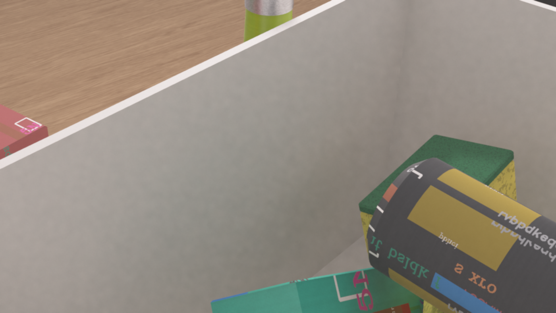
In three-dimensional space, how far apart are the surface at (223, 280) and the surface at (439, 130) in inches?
7.6
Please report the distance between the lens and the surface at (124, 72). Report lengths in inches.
110.8
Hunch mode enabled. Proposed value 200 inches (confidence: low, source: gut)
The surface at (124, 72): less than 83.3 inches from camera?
No
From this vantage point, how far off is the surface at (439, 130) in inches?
23.4
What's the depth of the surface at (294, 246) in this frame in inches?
22.7
